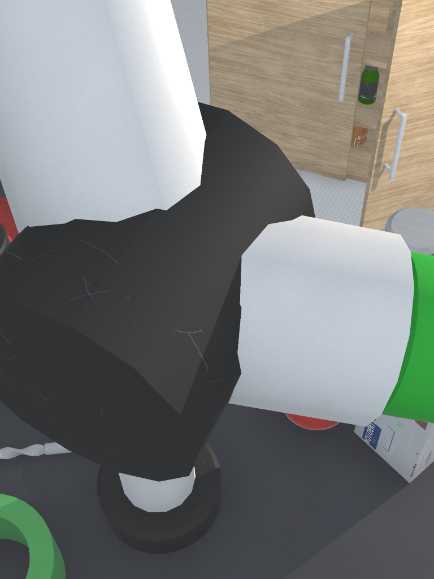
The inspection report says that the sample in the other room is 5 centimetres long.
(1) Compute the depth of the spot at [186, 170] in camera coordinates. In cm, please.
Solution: 20
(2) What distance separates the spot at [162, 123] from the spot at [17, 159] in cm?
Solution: 4
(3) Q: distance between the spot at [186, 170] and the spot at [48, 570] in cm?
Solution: 44
